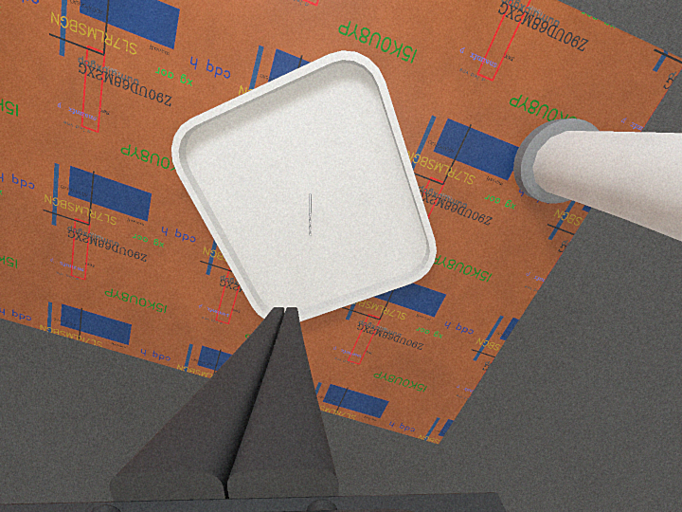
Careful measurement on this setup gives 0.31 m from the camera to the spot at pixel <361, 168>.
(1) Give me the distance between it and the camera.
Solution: It's 0.31 m.
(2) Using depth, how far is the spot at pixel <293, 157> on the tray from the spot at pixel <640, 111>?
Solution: 0.311 m
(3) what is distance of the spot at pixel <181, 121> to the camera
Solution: The depth is 0.3 m.
